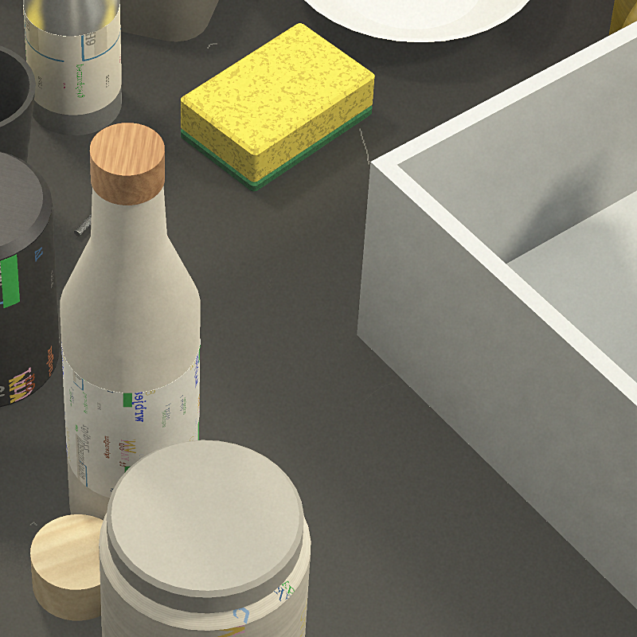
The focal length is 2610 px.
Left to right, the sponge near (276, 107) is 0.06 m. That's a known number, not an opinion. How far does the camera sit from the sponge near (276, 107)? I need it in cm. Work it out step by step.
Actual span = 6.0 cm, as given
Endpoints: (245, 57), (310, 155)
Span in pixels = √((310 − 245)² + (155 − 57)²) = 118 px
Depth = focal length × actual span / span in pixels = 2610 × 6.0 / 118 = 132.7 cm
